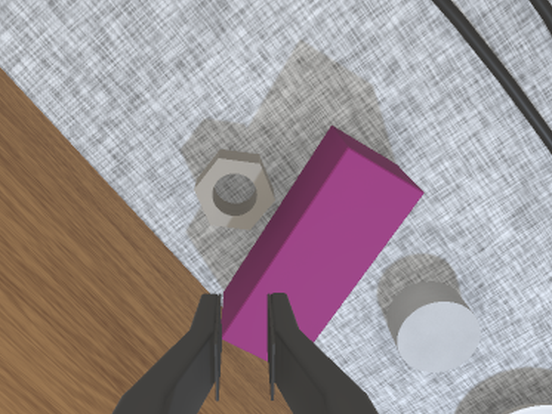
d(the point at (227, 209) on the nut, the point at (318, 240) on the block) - 6 centimetres
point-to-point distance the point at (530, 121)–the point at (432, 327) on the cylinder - 13 centimetres
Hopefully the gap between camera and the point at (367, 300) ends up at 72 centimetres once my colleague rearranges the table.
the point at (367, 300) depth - 34 centimetres
